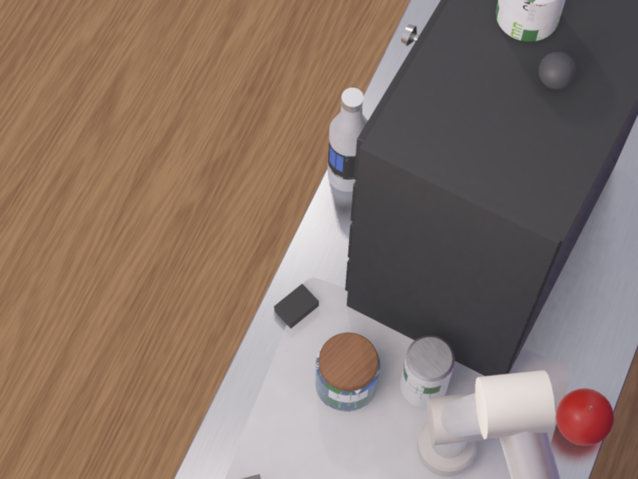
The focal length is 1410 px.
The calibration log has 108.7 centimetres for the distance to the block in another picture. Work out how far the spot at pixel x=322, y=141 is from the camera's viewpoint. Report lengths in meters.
~3.07 m
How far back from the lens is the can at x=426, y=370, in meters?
~1.89 m
